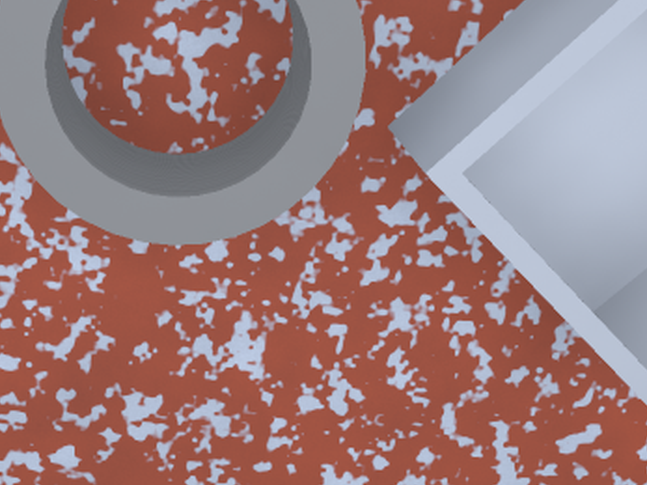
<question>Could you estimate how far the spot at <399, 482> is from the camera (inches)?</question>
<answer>15.9 in, roughly.</answer>
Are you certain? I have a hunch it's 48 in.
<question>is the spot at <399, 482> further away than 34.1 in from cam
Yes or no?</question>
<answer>No</answer>
